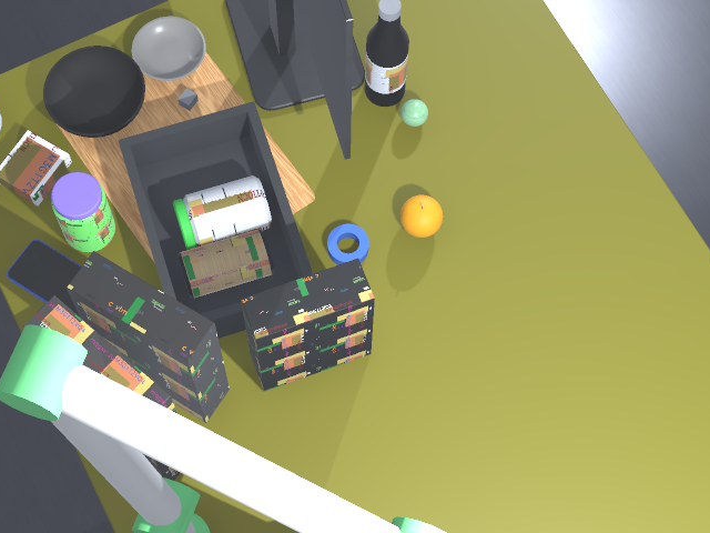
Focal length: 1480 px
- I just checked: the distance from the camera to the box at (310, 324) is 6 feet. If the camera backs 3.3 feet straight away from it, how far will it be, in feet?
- 9.3 feet
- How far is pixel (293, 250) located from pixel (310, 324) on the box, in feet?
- 0.7 feet
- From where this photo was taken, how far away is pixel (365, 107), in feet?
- 7.1 feet
